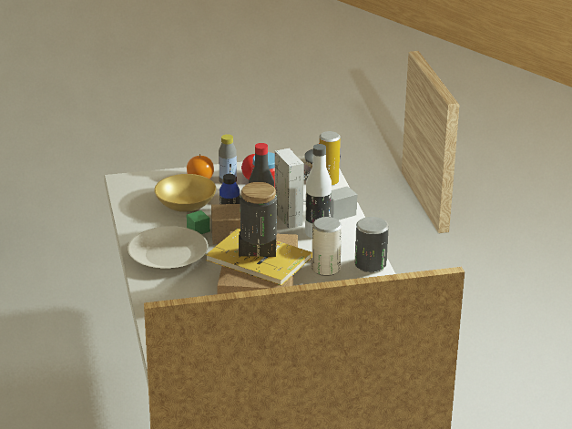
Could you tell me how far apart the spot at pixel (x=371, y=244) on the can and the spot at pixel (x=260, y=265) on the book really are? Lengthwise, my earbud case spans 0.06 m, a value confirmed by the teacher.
0.26 m.
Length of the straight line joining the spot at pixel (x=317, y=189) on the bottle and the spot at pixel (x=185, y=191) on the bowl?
0.4 m.
